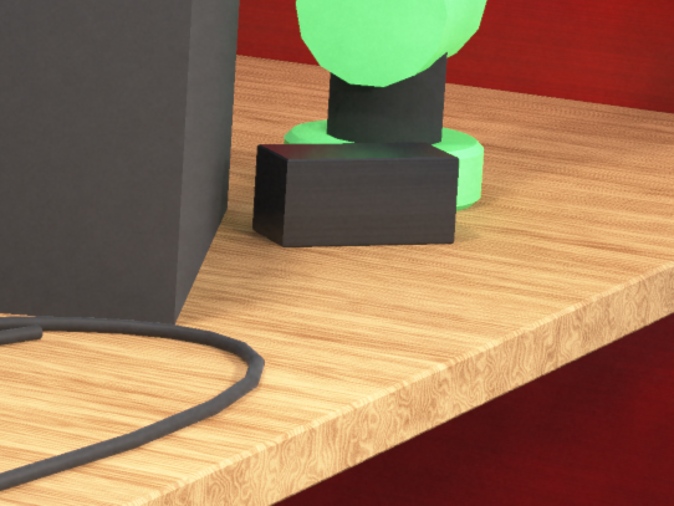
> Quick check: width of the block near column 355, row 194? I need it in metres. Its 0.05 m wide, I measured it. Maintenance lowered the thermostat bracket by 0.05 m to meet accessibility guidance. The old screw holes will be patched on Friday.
0.05 m
